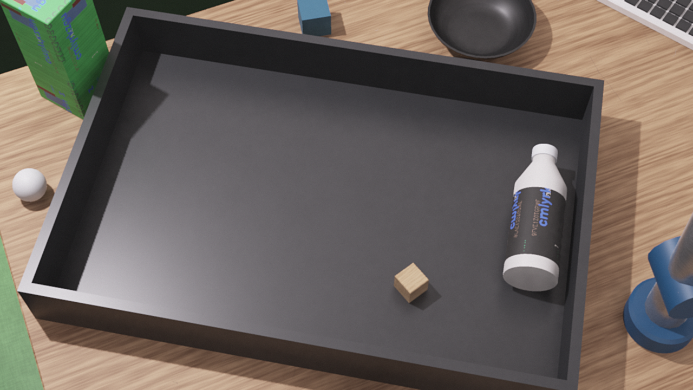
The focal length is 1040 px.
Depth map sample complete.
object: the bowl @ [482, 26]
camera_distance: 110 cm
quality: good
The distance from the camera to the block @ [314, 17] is 107.1 cm.
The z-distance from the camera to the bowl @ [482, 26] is 110 cm.
